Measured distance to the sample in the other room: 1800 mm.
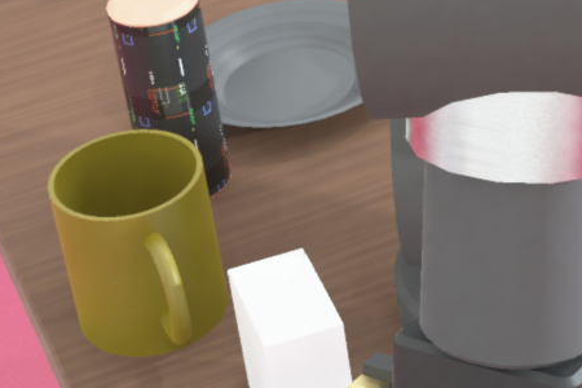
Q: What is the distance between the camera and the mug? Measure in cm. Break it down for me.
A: Actual size ≈ 12.3 cm
Edge pixels: (115, 134), (166, 352)
Size in pixels = √((166 - 115)² + (352 - 134)²) = 224 px
Focal length ≈ 2130 px
Depth = focal length × actual size / size in pixels = 2130 × 12.3 / 224 = 117.0 cm
